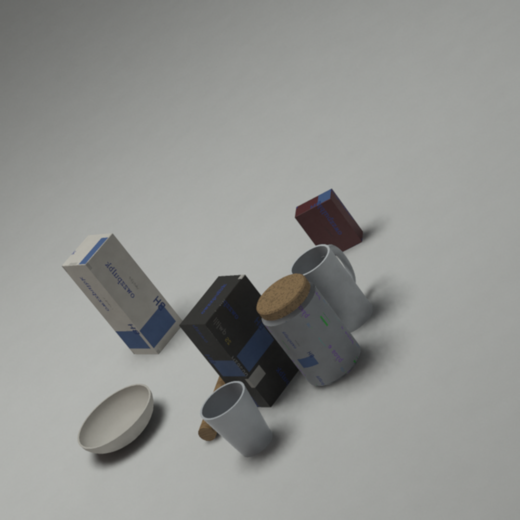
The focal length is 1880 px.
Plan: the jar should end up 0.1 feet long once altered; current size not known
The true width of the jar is 0.3 feet.
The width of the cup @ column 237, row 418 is 0.2 feet.
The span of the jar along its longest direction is 0.5 feet.
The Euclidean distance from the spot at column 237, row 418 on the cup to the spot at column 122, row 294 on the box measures 1.5 feet.
